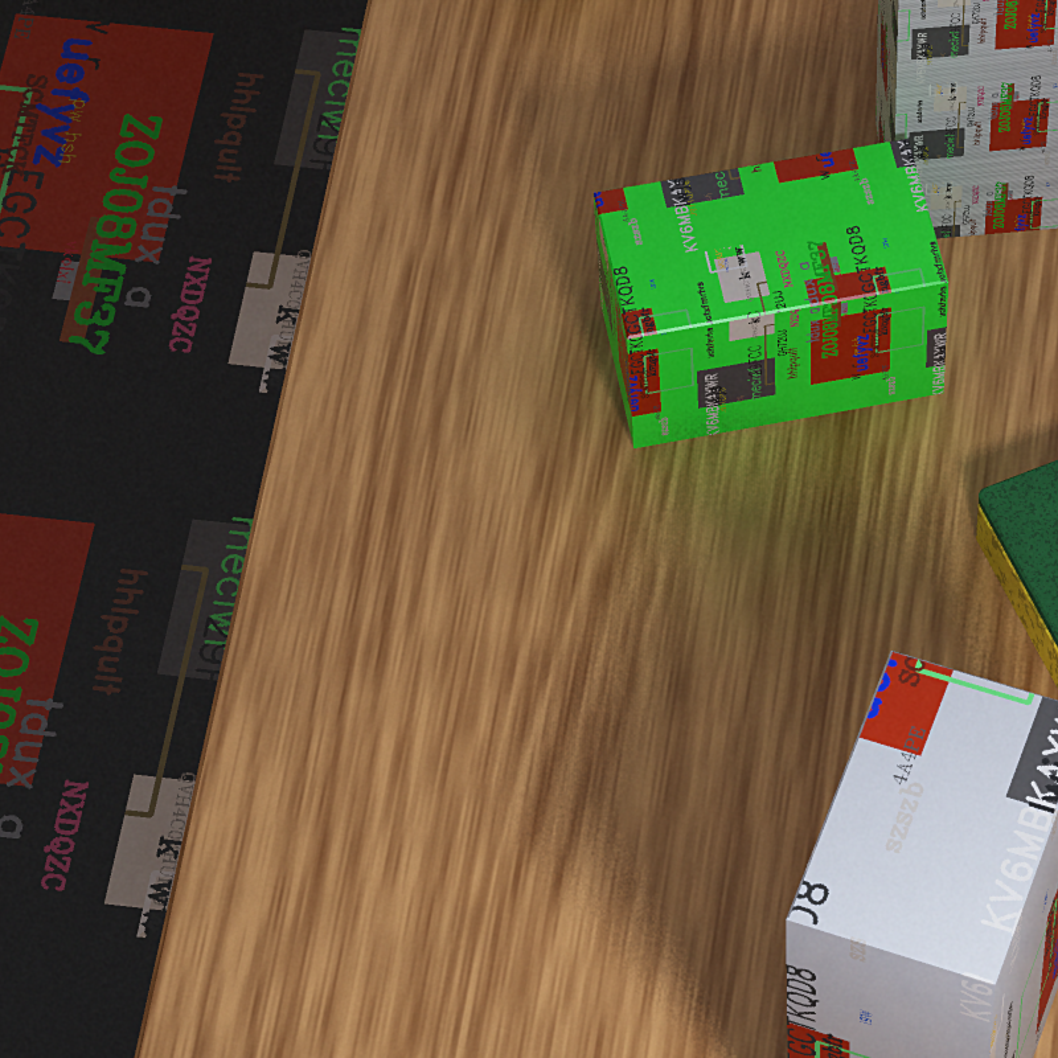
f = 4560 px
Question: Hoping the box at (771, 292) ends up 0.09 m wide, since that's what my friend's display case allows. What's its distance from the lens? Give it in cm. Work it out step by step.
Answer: Real size ~ 12.4 cm
Edge pixels: (605, 322), (942, 262)
Apparent size = sqrt((942 - 605)**2 + (322 - 262)**2) = 342 px
Distance = focal length * real size / apparent size = 4560 * 12.4 / 342 = 165.3 cm
